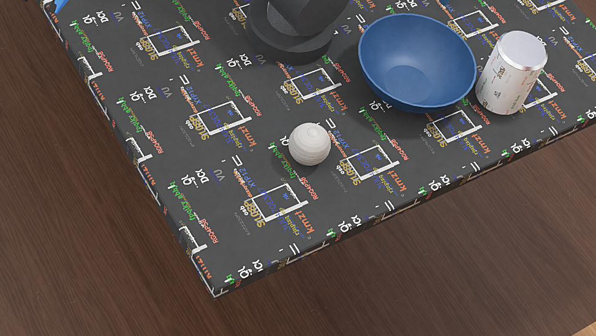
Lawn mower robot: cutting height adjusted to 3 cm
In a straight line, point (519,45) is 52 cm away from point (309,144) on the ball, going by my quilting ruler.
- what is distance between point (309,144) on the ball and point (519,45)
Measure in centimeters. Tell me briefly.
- Straight line: 52 cm.
